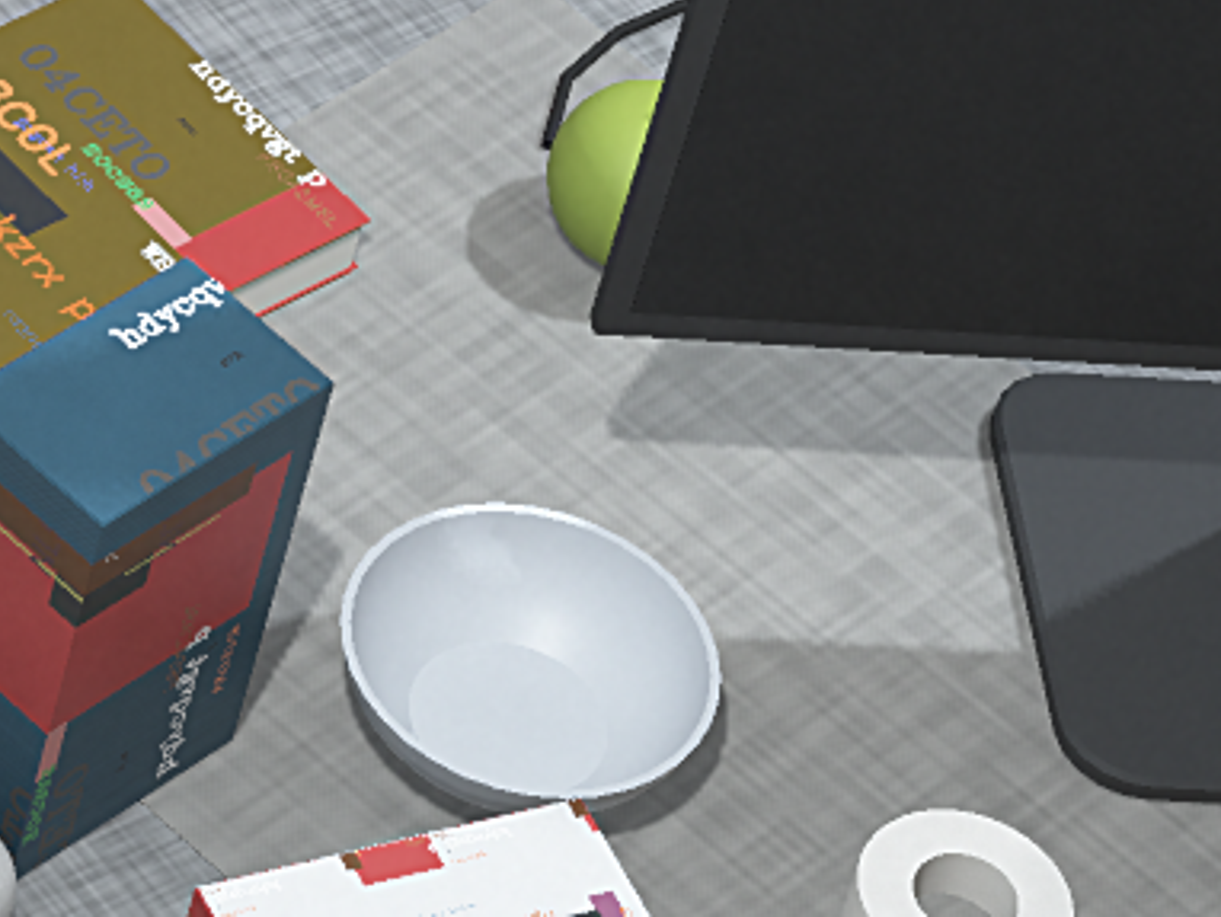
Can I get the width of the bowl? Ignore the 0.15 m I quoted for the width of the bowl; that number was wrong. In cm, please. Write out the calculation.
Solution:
Depth ≈ 248.9 cm
Endpoints: (346, 659), (717, 659)
Span in pixels = 717 - 346 = 371 px
Focal length ≈ 8310 px
Physical span = depth × span in pixels / focal length = 248.9 × 371 / 8310 = 11.1 cm
